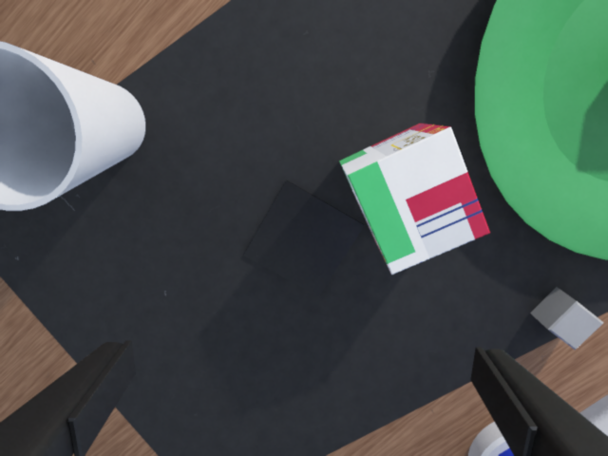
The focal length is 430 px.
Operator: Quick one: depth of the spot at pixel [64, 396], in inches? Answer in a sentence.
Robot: It's about 3.5 inches away.
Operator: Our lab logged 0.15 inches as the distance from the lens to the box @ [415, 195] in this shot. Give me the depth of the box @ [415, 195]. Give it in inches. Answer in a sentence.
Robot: That 0.15 inches doesn't fit this picture. I'd estimate 9.9 inches.
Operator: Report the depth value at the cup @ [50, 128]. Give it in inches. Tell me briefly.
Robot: Roughly 11.4 inches from the viewpoint.
